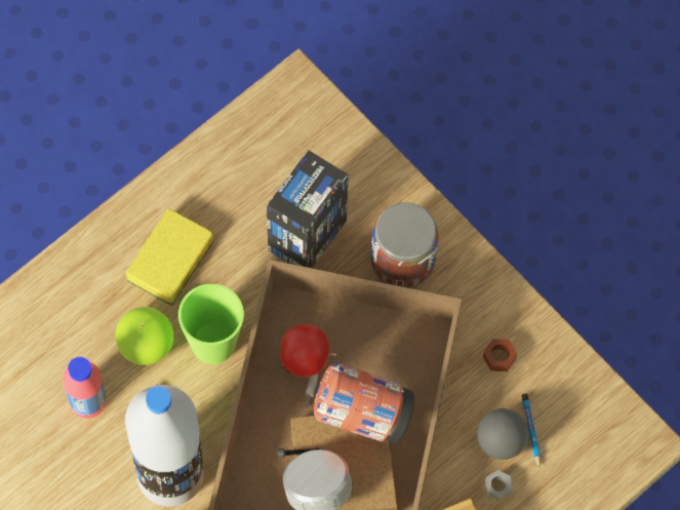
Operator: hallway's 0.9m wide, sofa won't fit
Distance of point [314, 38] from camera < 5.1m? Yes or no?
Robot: Yes
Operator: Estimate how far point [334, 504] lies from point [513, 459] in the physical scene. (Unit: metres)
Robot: About 0.3m
